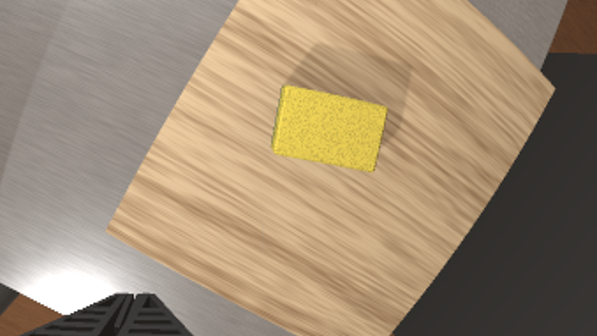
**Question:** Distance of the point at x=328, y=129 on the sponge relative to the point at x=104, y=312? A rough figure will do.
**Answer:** I get 32 centimetres.

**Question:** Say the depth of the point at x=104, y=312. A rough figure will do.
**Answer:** Maybe 11 centimetres.

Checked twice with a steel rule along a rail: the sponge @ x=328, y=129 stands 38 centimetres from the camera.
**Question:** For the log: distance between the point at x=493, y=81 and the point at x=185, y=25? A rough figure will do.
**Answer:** 31 centimetres

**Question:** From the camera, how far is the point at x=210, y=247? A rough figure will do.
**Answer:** That's 42 centimetres.

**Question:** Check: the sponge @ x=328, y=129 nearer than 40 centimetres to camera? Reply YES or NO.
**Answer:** YES

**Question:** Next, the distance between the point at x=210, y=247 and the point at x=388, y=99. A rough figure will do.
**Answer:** Straight line: 23 centimetres.

